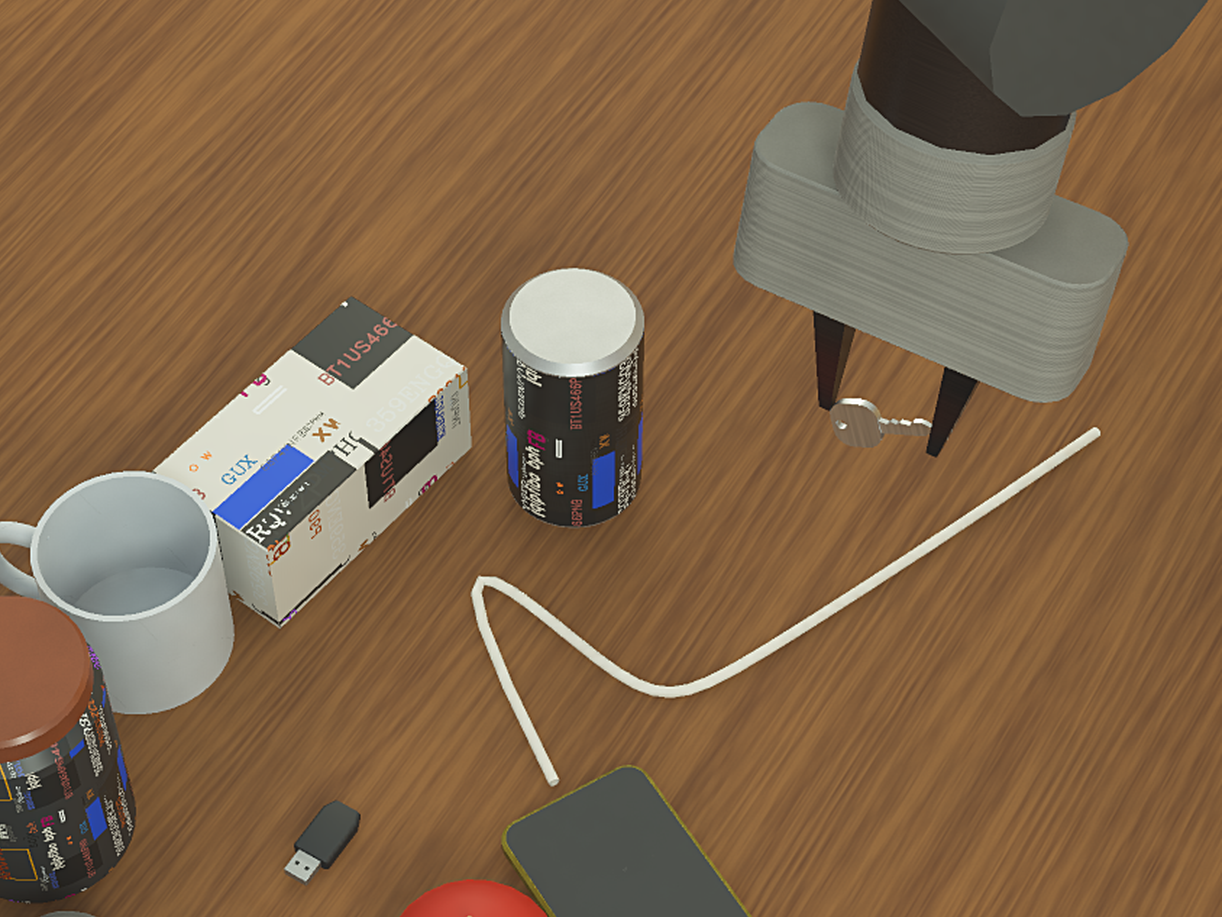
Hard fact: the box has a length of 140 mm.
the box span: 140 mm
